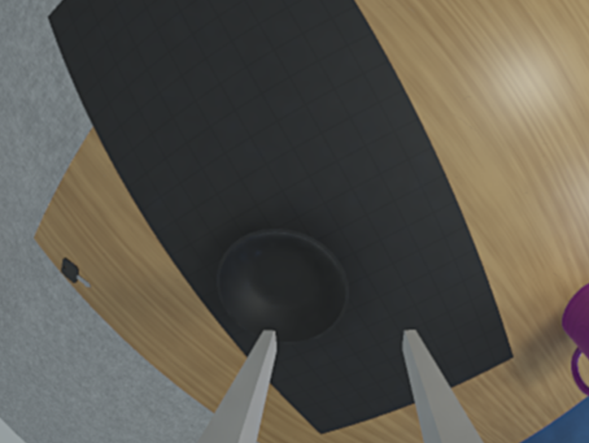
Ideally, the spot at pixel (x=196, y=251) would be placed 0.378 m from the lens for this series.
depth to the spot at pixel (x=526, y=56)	0.218 m.
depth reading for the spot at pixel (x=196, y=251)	0.318 m.
